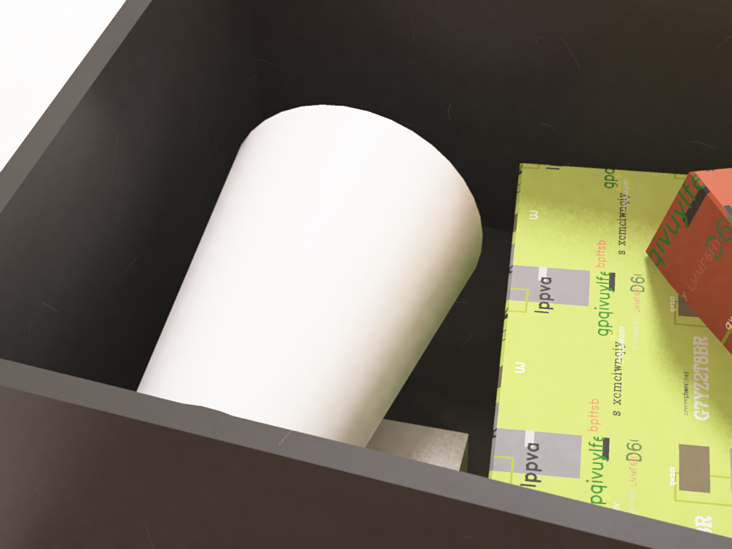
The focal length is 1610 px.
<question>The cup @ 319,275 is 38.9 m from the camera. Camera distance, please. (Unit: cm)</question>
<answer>I think there's been a mix-up: it looks like 38.9 cm, not 38.9 m.</answer>
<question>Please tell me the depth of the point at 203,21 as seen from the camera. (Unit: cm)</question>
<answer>45.7 cm.</answer>
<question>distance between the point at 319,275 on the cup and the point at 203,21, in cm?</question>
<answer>10.5 cm.</answer>
